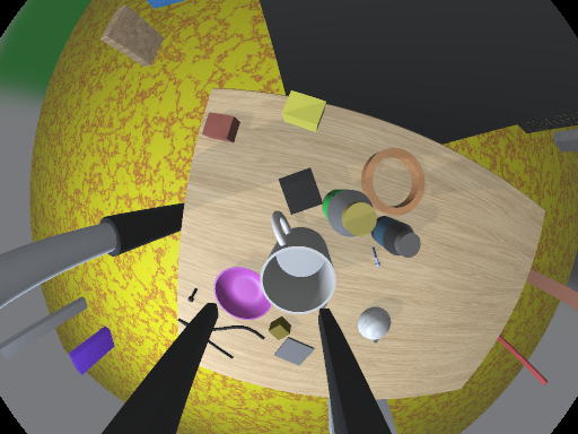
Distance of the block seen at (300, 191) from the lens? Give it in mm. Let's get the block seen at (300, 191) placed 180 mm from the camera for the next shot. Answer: 251 mm
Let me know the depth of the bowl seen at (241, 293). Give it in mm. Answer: 340 mm
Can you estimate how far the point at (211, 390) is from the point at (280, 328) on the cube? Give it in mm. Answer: 2199 mm
